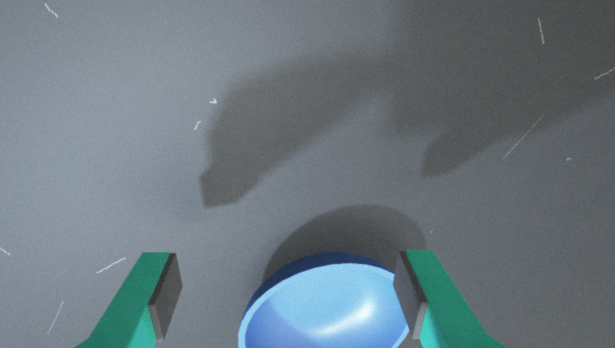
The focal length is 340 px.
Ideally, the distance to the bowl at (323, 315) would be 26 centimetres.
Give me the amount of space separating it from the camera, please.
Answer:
18.7 centimetres
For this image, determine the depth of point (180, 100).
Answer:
11.8 centimetres
